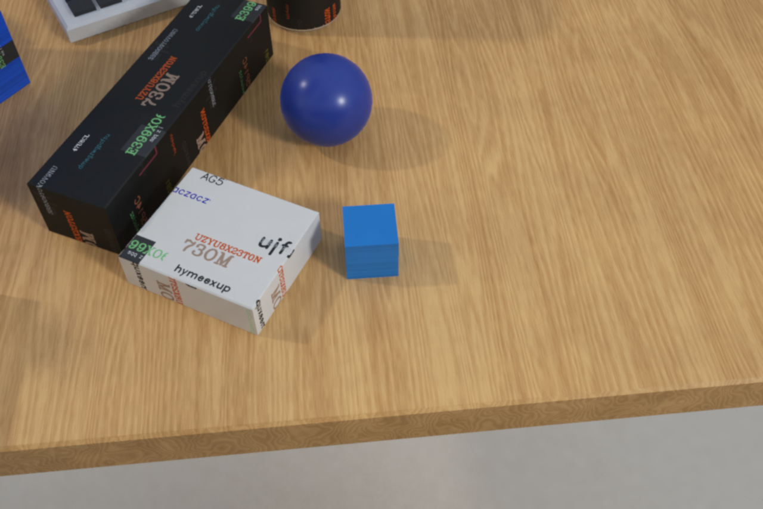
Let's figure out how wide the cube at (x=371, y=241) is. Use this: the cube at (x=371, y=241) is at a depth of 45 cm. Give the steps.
Distance = 45.0 cm (given)
Edges: (344, 242), (398, 239)
Size in pixels = √((398 - 344)² + (242 - 239)²) = 54 px
Focal length ≈ 870 px
True size = distance · size in pixels / focal length = 45.0 · 54 / 870 = 2.8 cm
